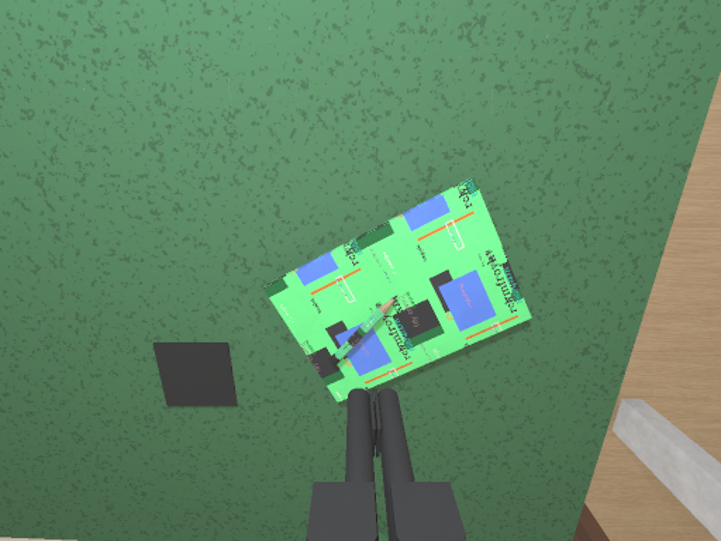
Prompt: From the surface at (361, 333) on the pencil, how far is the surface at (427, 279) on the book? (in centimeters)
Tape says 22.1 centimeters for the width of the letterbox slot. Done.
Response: Just about 7.6 centimeters.

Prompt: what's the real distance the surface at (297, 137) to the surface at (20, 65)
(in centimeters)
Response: approx 22 centimeters

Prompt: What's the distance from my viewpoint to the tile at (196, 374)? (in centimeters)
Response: About 31.8 centimeters from the camera.

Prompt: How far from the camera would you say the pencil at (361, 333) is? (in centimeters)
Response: The pencil at (361, 333) sits about 28.2 centimeters away.

